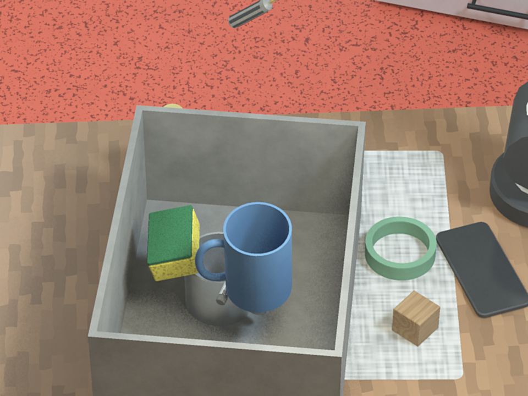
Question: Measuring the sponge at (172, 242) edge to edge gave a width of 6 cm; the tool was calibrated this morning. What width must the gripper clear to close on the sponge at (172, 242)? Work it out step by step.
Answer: True size = 6.0 cm, as given
There's nothing to calculate: the width is 6.0 cm.
